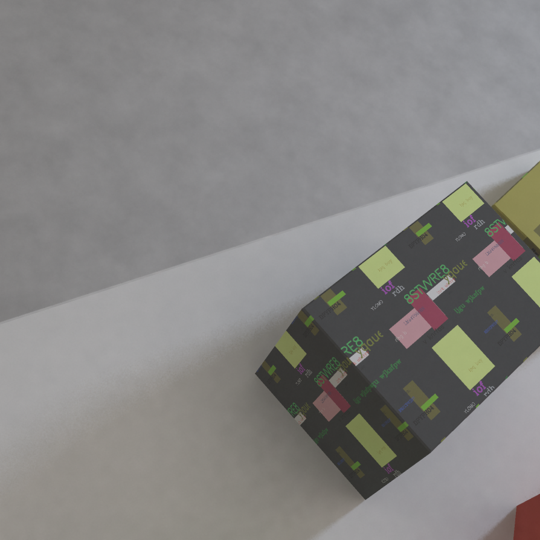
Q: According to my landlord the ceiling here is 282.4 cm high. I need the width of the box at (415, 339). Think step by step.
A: Depth ≈ 49.4 cm
Opposite edges: (351, 270), (477, 406)
Span in pixels = √((477 - 351)² + (406 - 270)²) = 185 px
Focal length ≈ 1030 px
Physical span = depth · span in pixels / focal length = 49.4 · 185 / 1030 = 8.9 cm
